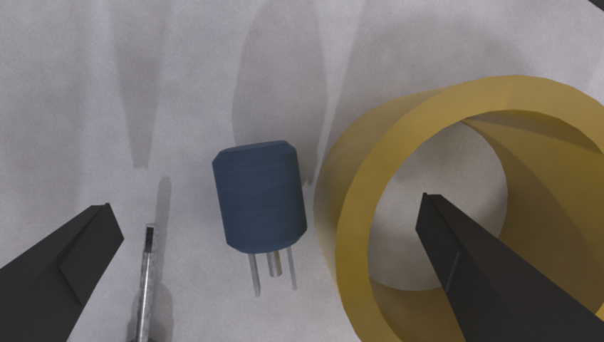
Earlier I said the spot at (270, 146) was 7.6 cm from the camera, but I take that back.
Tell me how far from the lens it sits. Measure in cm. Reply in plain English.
The camera is 9.7 cm from the spot at (270, 146).

